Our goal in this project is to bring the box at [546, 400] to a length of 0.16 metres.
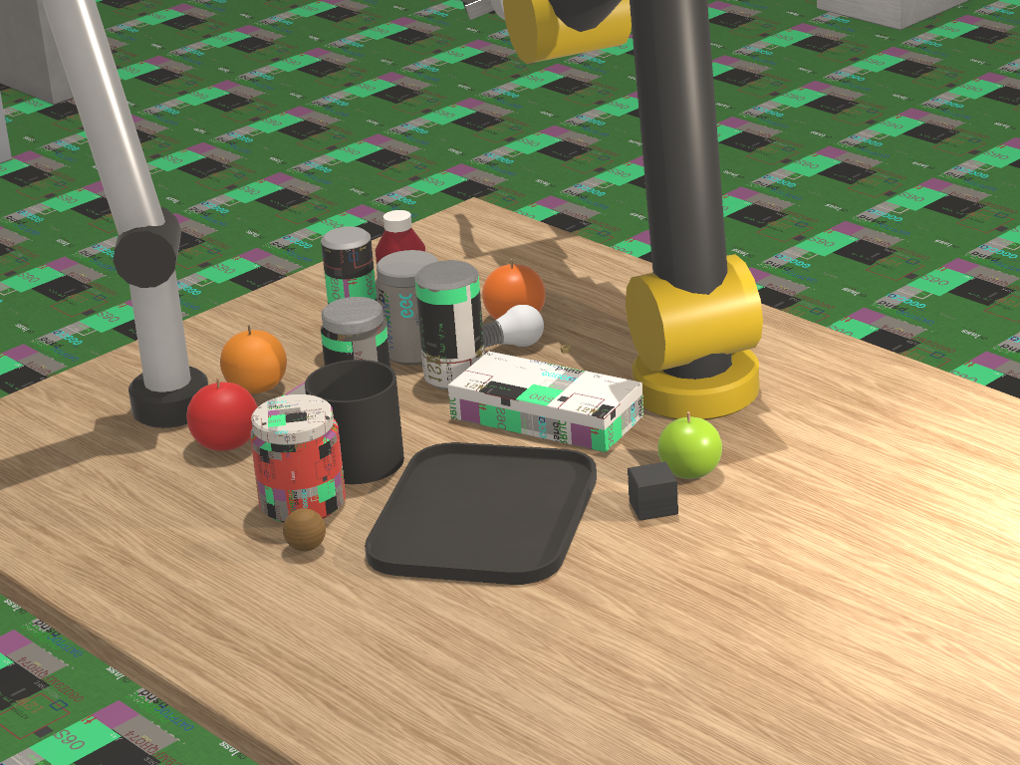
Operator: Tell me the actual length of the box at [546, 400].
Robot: 0.19 metres
